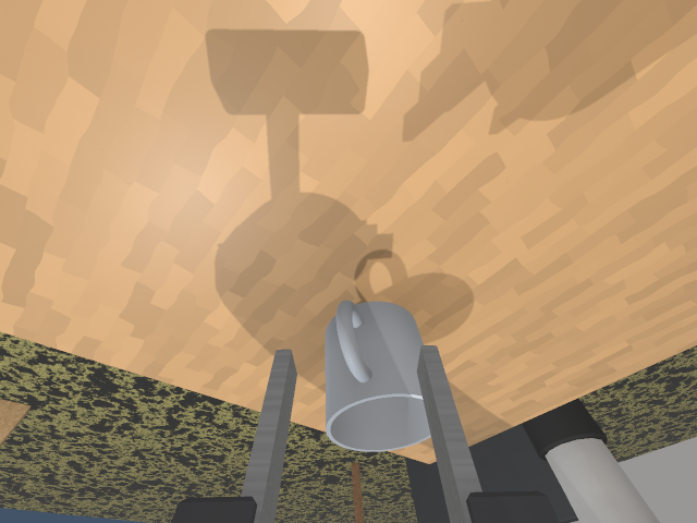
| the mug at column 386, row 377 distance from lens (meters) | 0.175 |
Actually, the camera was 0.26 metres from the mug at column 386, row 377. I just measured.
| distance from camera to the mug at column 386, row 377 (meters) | 0.26 |
